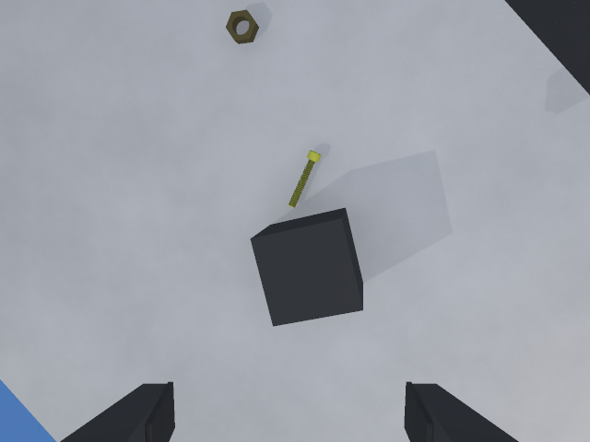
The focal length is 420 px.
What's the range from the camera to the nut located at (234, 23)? approx. 253 millimetres
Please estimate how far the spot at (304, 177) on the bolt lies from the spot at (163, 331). approx. 147 millimetres
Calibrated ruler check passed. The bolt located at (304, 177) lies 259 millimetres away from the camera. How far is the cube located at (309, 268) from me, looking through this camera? approx. 222 millimetres
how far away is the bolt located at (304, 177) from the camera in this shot 259 millimetres
